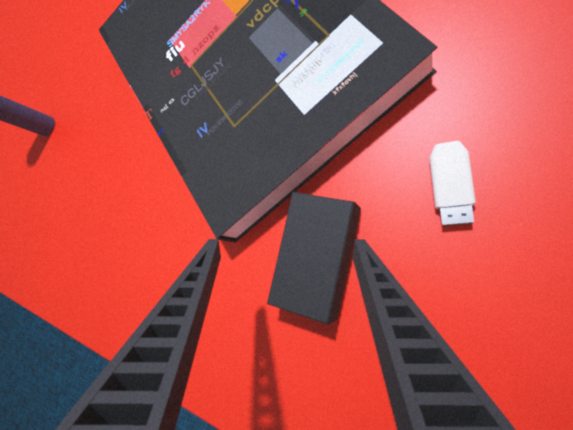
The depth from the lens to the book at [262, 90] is 0.201 meters.
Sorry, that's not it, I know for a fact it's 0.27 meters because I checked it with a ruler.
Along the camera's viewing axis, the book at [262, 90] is 0.27 meters out.
